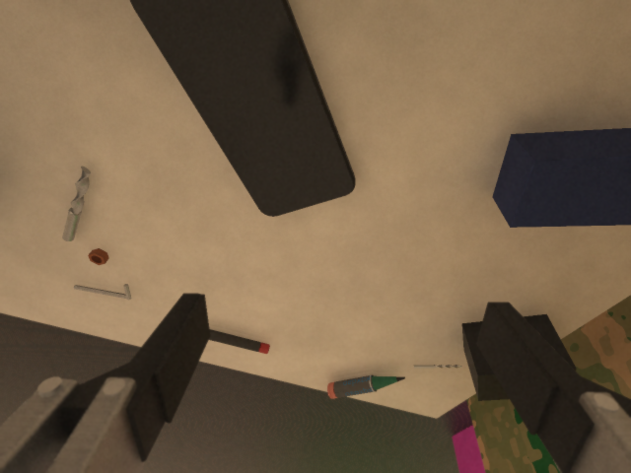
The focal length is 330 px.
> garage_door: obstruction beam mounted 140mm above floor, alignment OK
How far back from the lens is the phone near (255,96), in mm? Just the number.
187
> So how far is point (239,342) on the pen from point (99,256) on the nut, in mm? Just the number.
157
